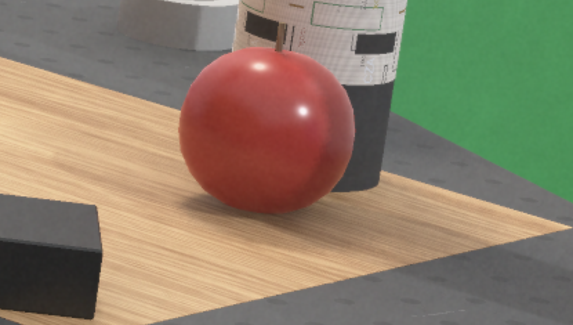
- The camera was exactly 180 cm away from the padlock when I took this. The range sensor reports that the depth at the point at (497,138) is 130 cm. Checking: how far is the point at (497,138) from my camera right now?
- 130 cm.
